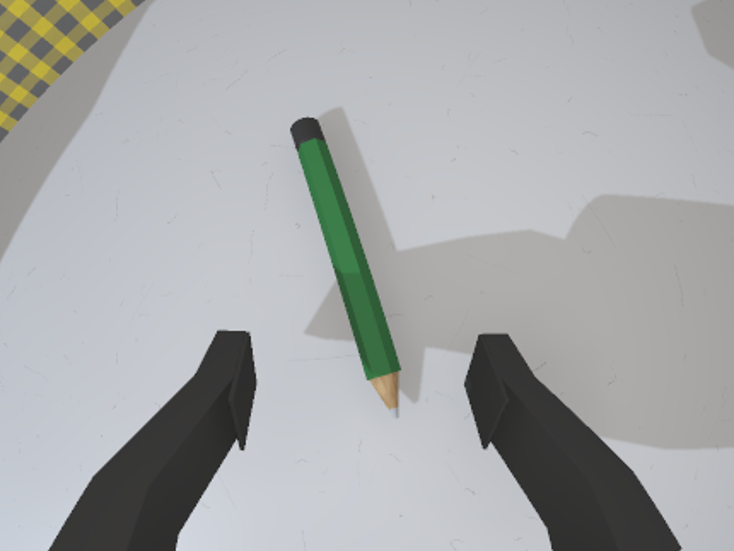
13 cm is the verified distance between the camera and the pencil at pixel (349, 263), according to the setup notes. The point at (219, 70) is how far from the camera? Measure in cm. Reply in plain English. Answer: The point at (219, 70) is at a depth of 17 cm.
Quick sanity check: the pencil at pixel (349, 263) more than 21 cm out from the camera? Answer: No
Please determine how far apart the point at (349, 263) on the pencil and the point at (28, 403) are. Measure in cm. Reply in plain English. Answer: Measured point to point, the point at (349, 263) on the pencil and the point at (28, 403) are 18 cm apart.
